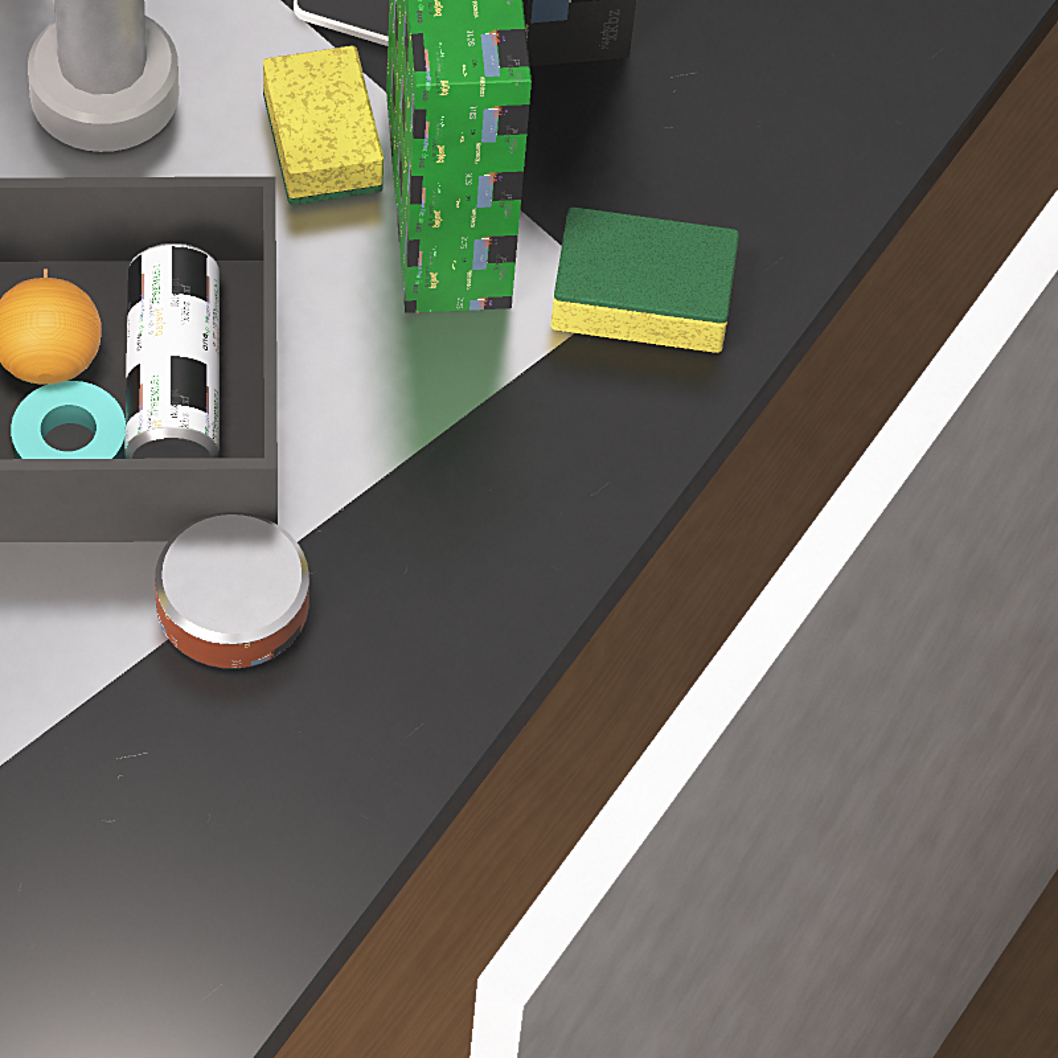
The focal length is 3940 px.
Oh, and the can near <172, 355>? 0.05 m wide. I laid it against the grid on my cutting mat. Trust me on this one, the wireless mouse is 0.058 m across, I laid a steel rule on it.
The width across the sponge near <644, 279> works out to 0.1 m.
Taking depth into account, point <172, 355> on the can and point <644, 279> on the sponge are 0.27 m apart.
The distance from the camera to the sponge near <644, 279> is 2.19 m.
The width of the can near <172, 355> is 0.05 m.
